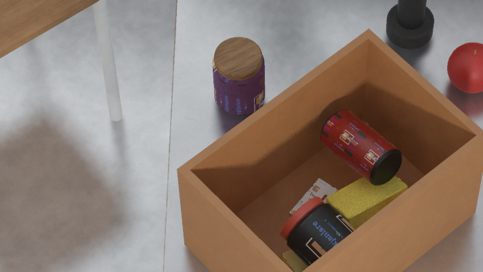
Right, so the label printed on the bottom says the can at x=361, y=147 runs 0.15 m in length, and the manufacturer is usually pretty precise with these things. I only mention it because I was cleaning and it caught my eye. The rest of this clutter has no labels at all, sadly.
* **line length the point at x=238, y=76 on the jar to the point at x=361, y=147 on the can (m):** 0.27
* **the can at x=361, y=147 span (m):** 0.15
